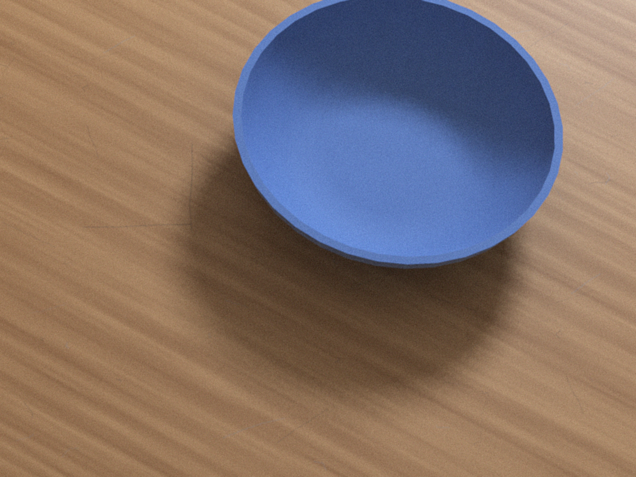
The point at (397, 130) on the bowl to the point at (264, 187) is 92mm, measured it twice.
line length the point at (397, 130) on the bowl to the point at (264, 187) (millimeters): 92
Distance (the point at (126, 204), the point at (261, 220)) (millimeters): 62
